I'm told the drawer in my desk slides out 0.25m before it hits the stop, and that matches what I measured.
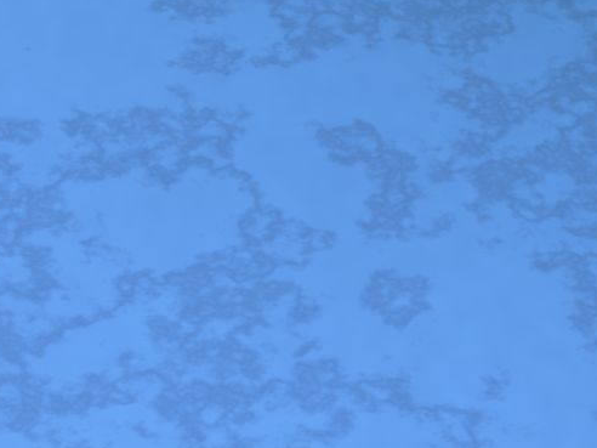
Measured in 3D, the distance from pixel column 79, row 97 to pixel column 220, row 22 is 0.09m.
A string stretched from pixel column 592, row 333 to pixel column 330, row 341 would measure 0.11m.
